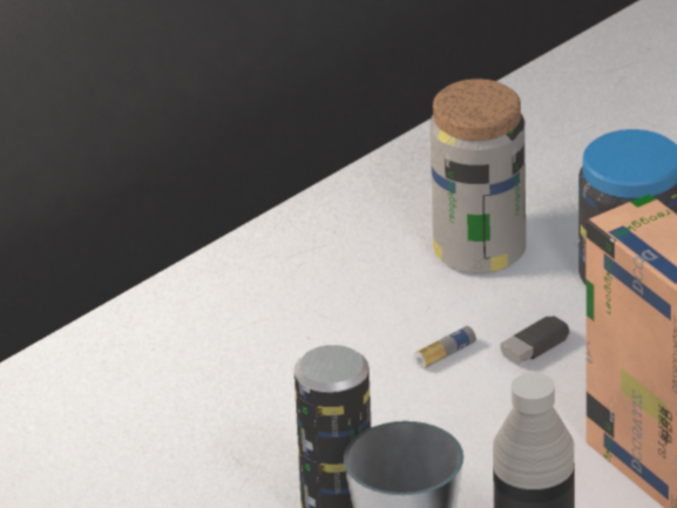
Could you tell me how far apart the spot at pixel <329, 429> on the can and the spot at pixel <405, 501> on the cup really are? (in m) 0.09 metres.
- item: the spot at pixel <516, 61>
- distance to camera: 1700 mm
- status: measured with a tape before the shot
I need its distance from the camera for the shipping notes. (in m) 1.7 metres.
